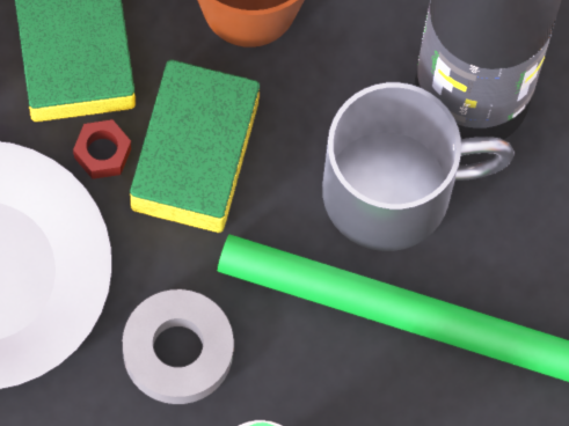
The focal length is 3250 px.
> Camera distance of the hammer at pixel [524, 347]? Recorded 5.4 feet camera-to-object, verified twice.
5.4 feet
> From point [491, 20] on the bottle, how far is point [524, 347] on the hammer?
0.6 feet
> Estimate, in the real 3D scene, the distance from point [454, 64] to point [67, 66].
0.7 feet
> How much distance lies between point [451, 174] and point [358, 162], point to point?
0.3 feet
